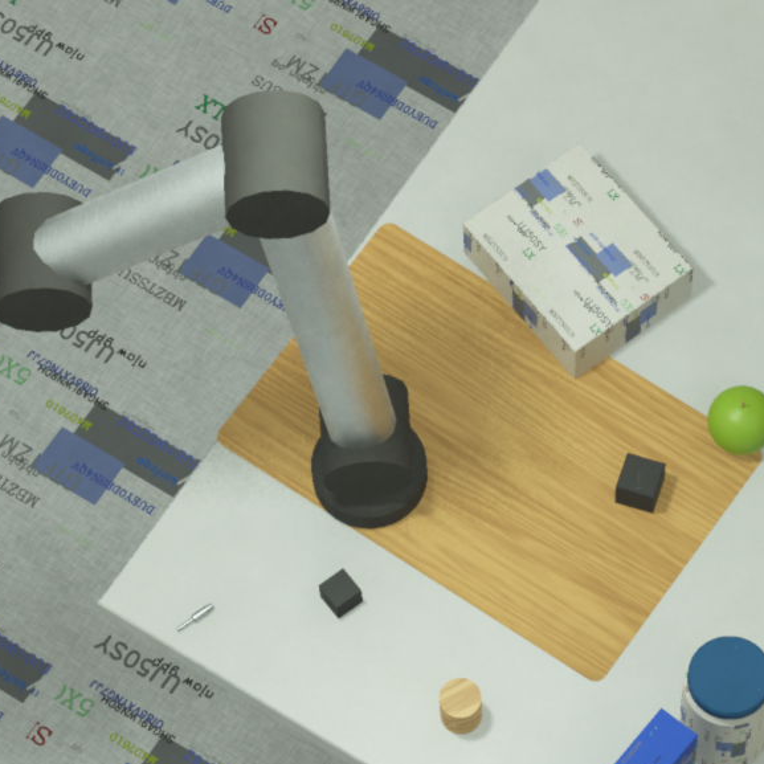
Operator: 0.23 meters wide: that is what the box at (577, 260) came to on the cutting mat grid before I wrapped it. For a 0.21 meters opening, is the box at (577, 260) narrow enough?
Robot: no
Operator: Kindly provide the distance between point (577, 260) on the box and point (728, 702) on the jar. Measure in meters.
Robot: 0.63
